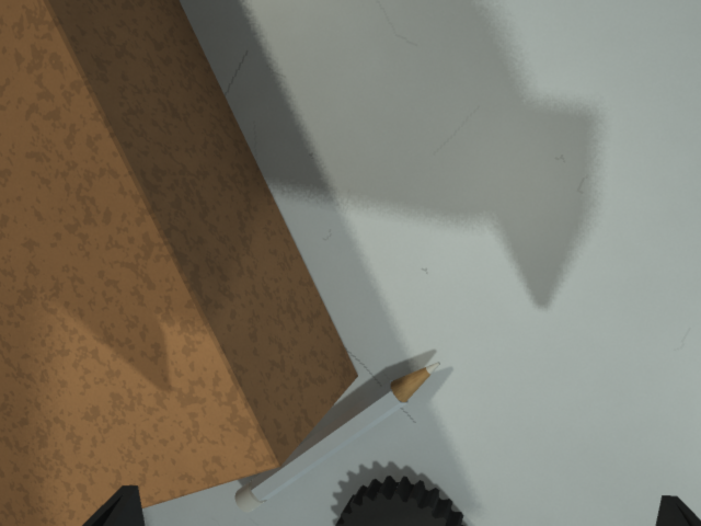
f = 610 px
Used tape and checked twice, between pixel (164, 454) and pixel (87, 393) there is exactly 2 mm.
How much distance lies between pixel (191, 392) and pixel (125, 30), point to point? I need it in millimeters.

That's roughly 103 mm.

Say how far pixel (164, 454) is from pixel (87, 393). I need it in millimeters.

2 mm can't be right. It looks like about 29 mm.

